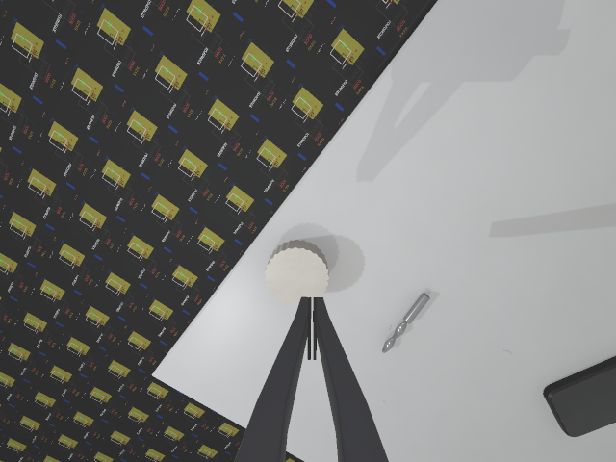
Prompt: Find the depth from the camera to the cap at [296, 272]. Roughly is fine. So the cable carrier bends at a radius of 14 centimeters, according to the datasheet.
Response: Seen from the camera, the cap at [296, 272] lies at a depth of 20 centimeters.

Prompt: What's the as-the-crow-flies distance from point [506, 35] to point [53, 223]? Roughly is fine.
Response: Straight-line distance, point [506, 35] to point [53, 223]: 153 centimeters.

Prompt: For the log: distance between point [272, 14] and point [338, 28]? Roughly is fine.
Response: A straight line from point [272, 14] to point [338, 28] would be 23 centimeters long.

